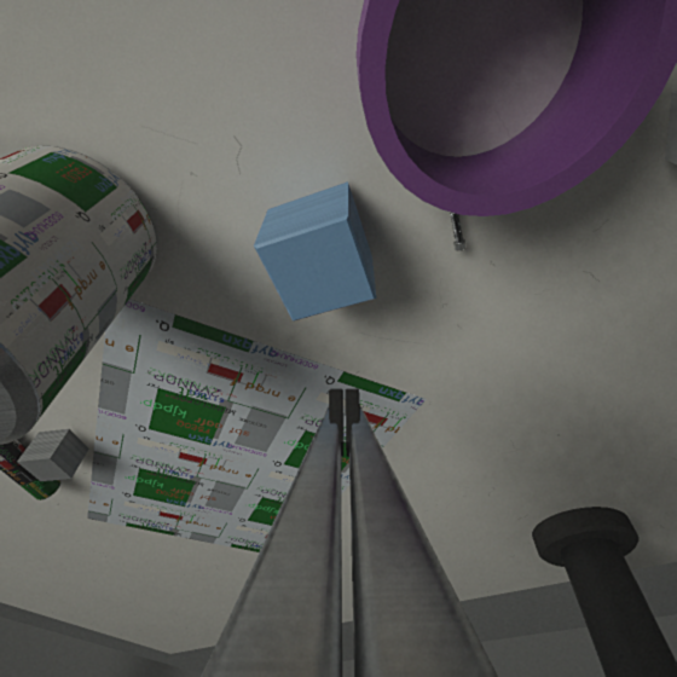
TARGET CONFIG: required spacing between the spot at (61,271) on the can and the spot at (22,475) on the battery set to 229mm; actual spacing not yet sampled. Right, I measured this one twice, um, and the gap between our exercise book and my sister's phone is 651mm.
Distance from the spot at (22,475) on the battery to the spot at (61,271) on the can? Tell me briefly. About 272mm, straight-line.
